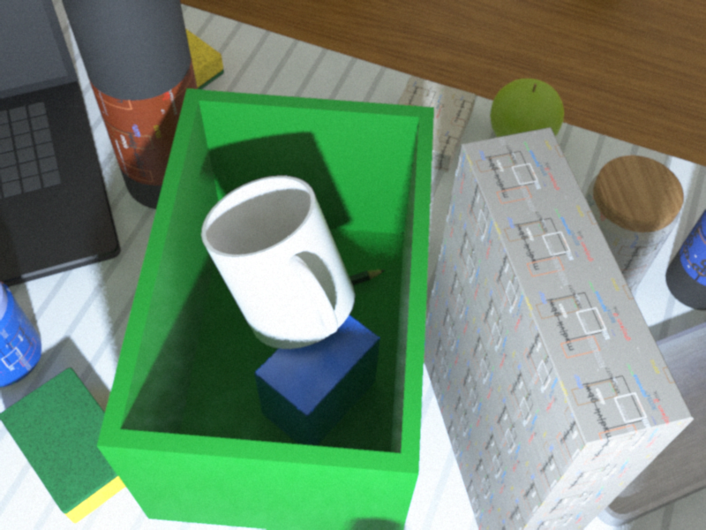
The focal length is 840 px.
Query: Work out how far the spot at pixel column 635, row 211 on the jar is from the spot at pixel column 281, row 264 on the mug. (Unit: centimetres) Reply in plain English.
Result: roughly 29.2 centimeters
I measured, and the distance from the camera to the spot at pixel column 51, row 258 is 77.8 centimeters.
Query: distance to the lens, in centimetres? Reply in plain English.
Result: From what you told me, 77.8 centimeters.
